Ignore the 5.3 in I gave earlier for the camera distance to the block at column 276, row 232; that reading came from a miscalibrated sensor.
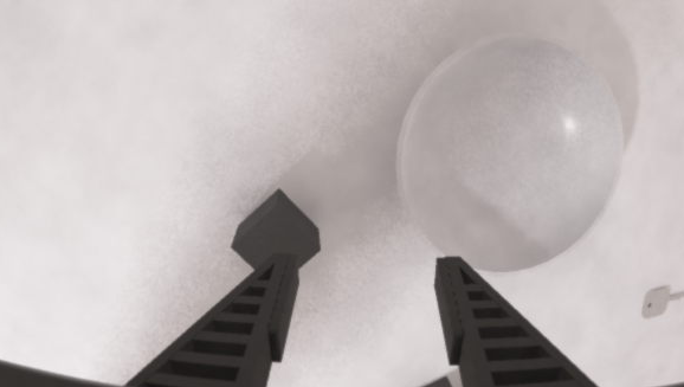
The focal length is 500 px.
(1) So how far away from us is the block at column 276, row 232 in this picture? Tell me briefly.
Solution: Roughly 10.3 in.
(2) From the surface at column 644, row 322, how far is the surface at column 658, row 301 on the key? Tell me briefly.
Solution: Roughly 0.9 in in a straight line.
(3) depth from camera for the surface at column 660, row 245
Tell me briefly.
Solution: Roughly 12.9 in.
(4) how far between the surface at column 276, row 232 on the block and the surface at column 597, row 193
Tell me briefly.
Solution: About 7.6 in, straight-line.
